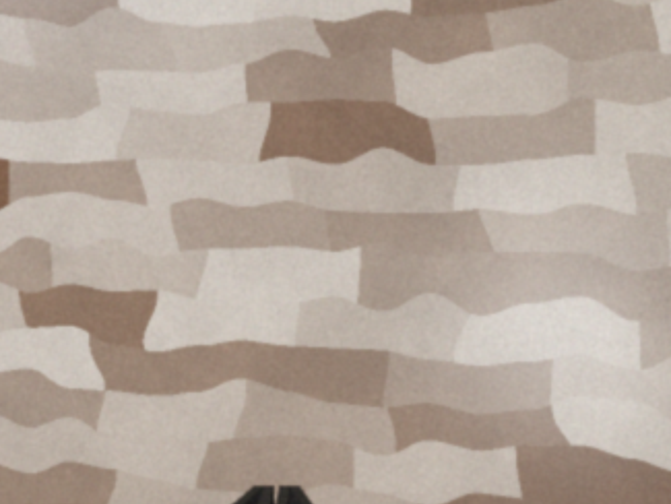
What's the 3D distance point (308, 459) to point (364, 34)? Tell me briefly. Close to 15.3 centimeters.
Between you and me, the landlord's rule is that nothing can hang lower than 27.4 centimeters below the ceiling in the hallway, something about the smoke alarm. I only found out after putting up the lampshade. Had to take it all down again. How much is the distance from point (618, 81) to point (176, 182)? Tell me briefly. About 16.1 centimeters, straight-line.
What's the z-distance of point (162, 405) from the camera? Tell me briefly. 33.2 centimeters, roughly.
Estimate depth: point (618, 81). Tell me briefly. About 28.7 centimeters.
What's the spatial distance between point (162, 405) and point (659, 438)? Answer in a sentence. It comes to 17.7 centimeters.
